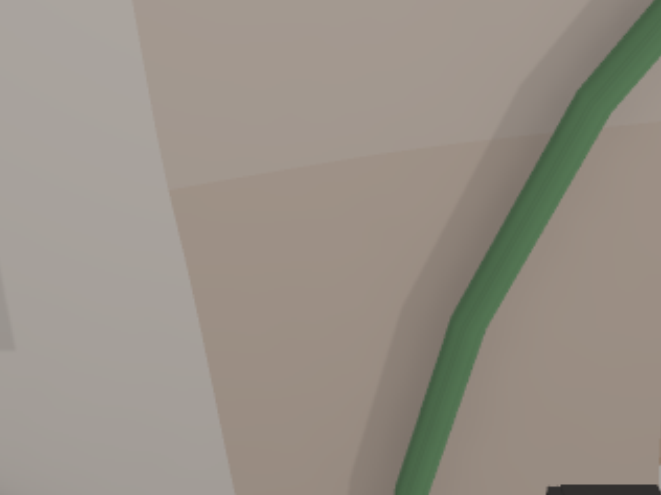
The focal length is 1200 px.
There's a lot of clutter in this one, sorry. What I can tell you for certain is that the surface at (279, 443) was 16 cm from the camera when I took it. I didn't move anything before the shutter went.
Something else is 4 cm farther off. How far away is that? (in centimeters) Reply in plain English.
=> It works out to 20 cm.
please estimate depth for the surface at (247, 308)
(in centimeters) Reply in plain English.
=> The surface at (247, 308) sits 15 cm from the camera.
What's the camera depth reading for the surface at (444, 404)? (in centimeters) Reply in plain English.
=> The depth at the surface at (444, 404) is 15.2 cm.
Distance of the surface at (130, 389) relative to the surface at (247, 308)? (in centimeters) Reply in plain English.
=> The 3D distance between the surface at (247, 308) and the surface at (130, 389) comes to 2 cm.
